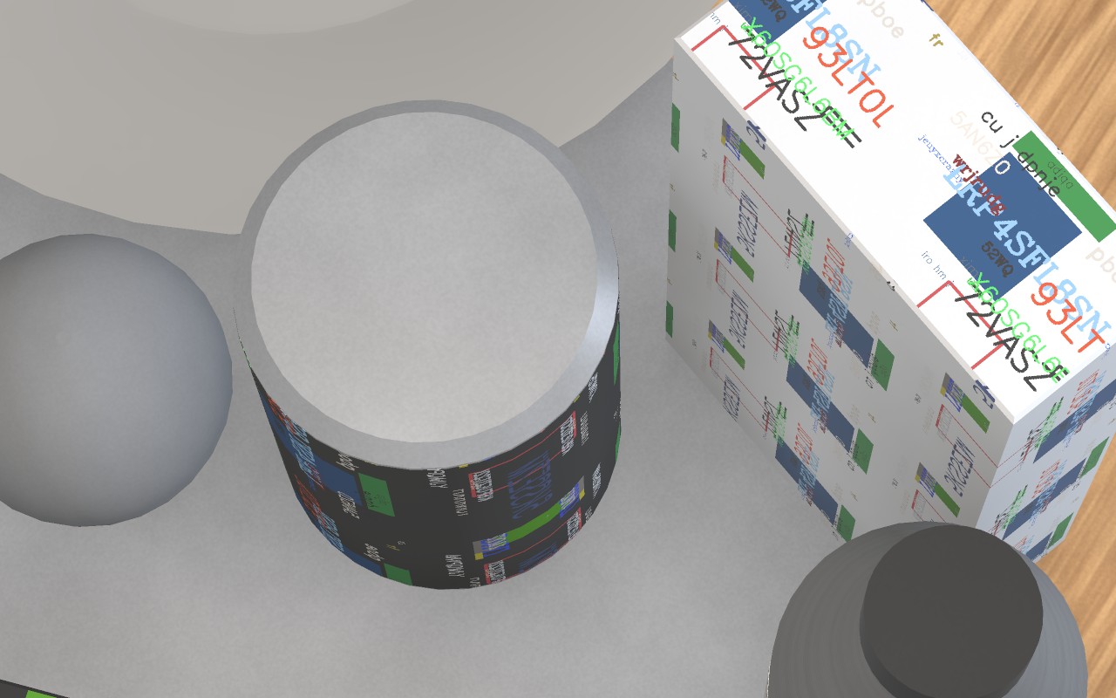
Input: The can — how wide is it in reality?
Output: 7.2 cm.
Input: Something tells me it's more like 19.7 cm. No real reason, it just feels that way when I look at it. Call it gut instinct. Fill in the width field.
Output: 7.2 cm.
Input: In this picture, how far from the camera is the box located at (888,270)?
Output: 62.2 cm.
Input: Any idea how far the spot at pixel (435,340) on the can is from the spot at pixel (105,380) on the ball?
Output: 8.6 cm.
